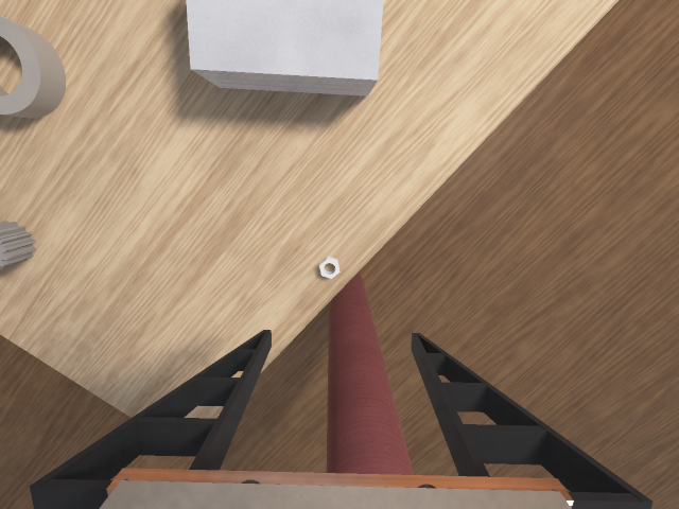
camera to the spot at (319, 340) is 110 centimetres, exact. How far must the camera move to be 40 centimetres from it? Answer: 70 centimetres
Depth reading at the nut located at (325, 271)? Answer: 28 centimetres
